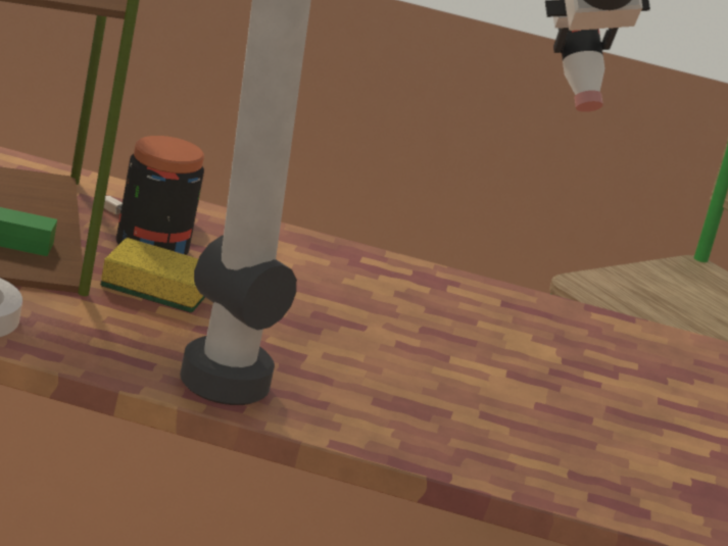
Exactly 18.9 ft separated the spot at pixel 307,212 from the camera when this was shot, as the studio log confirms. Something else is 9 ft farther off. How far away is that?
Going by the figure you gave, it's 27.9 ft.
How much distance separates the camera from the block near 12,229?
8.5 ft.
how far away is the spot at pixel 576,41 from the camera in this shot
Depth: 8.5 ft.
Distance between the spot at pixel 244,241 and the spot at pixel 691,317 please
Straight line: 6.8 ft.
